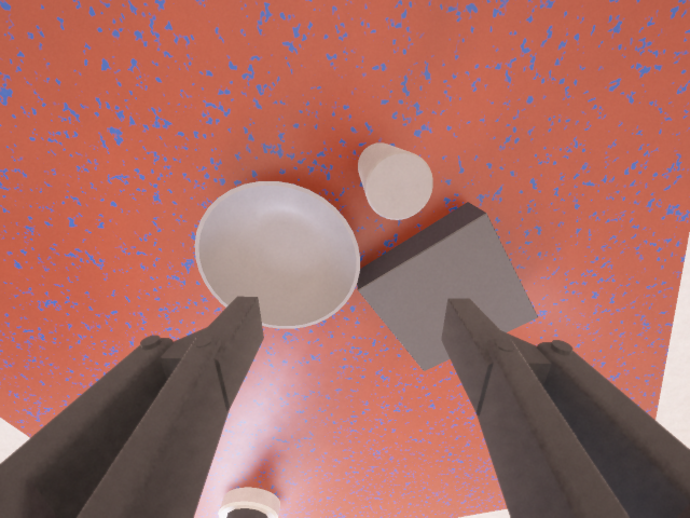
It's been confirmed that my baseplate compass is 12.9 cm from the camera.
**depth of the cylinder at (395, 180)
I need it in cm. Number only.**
12.7

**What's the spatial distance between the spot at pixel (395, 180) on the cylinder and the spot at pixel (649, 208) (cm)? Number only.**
24.5

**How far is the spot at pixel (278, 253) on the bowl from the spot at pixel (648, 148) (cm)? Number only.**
29.6

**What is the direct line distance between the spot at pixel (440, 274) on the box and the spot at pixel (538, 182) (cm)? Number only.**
10.6

